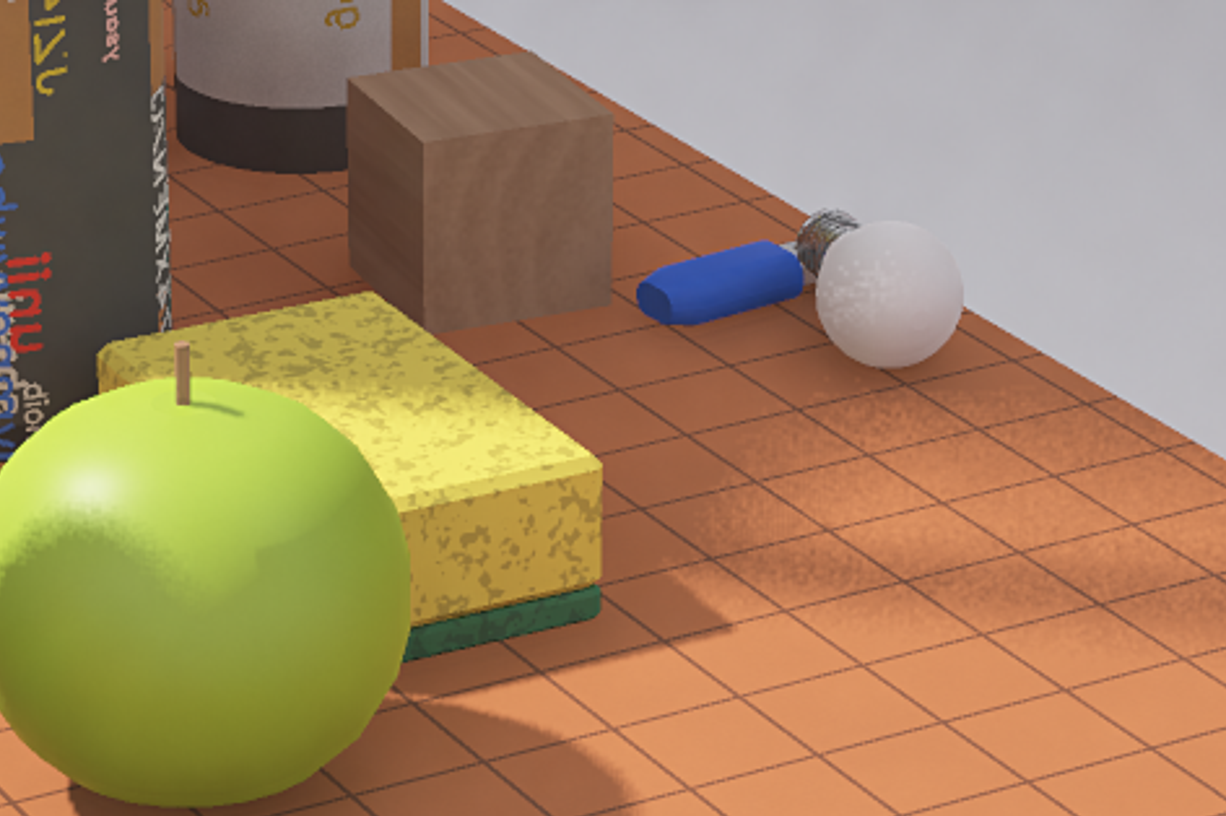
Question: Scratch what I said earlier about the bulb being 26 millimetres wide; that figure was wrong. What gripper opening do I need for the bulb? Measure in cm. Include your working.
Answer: Distance ≈ 98.4 cm
Edge pixels: (815, 306), (952, 256)
Size in pixels = √((952 - 815)² + (306 - 256)²) = 146 px
Focal length ≈ 5100 px
True size = distance × size in pixels / focal length = 98.4 × 146 / 5100 = 2.8 cm
